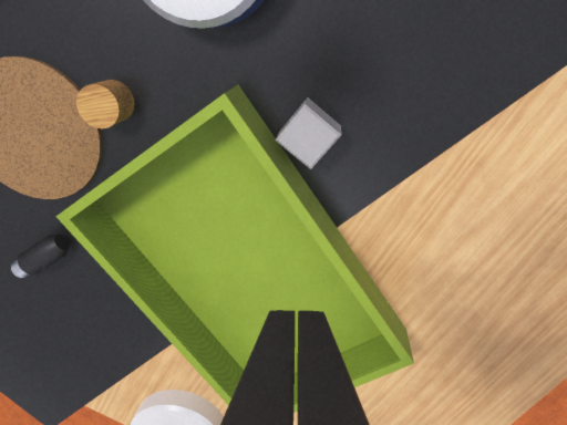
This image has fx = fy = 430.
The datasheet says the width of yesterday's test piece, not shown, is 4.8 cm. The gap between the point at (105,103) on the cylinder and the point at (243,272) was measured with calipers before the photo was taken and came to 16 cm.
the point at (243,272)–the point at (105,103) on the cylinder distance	16 cm
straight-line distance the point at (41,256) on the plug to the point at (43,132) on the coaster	9.8 cm
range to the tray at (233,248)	34 cm
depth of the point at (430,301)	34.4 cm
